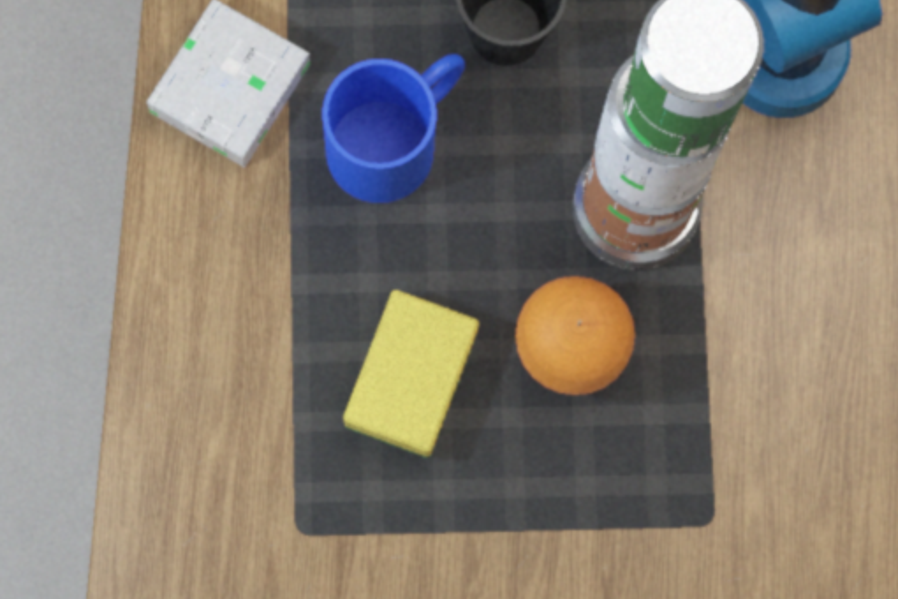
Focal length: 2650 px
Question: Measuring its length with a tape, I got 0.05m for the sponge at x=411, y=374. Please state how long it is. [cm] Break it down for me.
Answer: Real span ≈ 5.0 cm (your figure)
Answer: 5.0 cm
